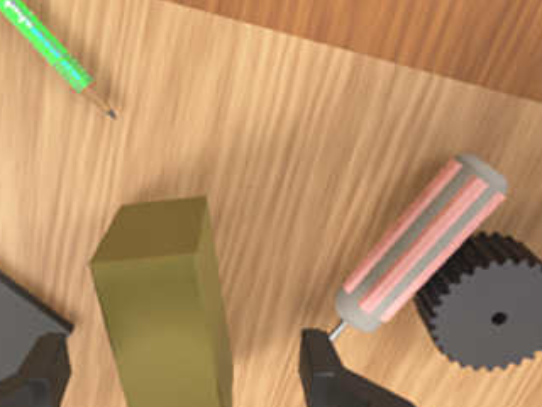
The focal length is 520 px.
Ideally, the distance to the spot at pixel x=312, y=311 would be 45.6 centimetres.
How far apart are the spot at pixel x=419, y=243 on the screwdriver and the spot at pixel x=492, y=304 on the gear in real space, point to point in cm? 3.8 centimetres
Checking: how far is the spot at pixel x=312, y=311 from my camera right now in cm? 22.2 centimetres
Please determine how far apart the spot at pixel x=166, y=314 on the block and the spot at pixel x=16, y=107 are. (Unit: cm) 9.4 centimetres
